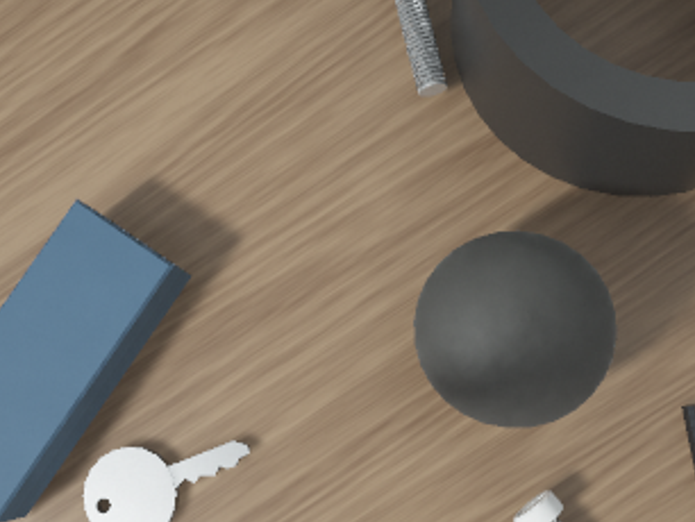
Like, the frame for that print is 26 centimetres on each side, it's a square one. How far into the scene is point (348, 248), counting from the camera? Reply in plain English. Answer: Point (348, 248) has a depth from the camera of 21.4 centimetres.
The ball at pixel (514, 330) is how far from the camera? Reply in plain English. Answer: The ball at pixel (514, 330) is at a depth of 16.3 centimetres.
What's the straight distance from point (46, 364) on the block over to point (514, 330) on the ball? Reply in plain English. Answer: Going straight from point (46, 364) on the block to point (514, 330) on the ball covers 11.3 centimetres.
